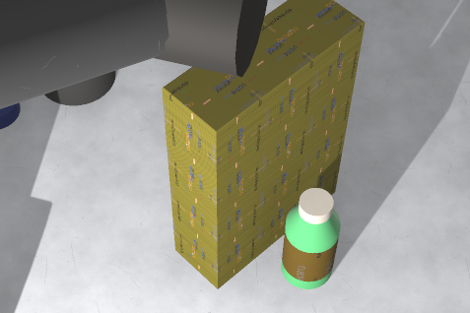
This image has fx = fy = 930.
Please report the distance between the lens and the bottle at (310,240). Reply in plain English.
Estimated at 83cm.

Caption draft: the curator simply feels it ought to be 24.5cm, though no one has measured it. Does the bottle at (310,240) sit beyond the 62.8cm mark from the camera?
yes

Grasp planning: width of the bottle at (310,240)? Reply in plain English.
Probably around 4.8cm.

